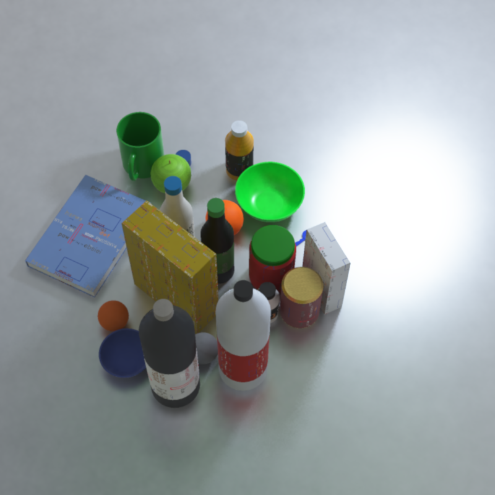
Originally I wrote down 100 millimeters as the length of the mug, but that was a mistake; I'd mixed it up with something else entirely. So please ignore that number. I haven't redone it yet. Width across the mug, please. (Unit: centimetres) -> 8 cm or so.
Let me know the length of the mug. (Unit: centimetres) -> Roughly 13 cm.
